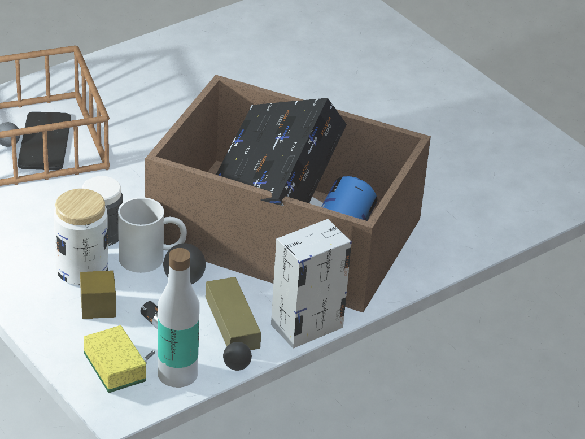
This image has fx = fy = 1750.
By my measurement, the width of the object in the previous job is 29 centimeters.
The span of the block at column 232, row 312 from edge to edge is 5 centimeters.
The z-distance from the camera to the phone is 302 centimeters.
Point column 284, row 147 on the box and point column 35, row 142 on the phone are 52 centimeters apart.
